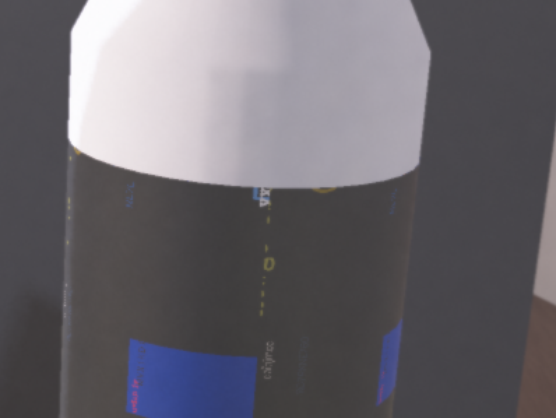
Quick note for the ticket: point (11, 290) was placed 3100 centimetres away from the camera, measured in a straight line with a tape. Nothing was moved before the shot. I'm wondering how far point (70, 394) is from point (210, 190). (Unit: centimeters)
The distance is about 5.5 centimetres.
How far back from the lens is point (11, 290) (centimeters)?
Roughly 69.7 centimetres. The 3100 centimetres figure must have the wrong number or unit.
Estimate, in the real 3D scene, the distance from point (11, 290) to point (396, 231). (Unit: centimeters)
Close to 47.8 centimetres.
